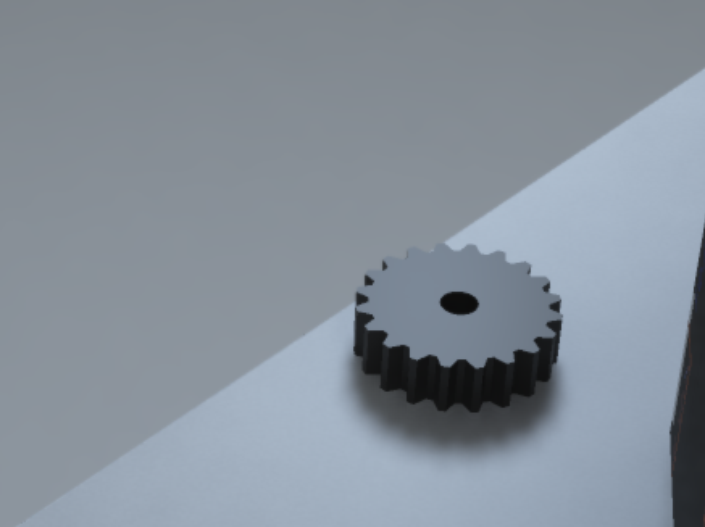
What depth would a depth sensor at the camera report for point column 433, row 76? Approx. 2064 mm
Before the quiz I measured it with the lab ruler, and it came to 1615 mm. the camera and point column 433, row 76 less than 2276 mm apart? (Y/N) Y
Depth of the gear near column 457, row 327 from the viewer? Approx. 270 mm
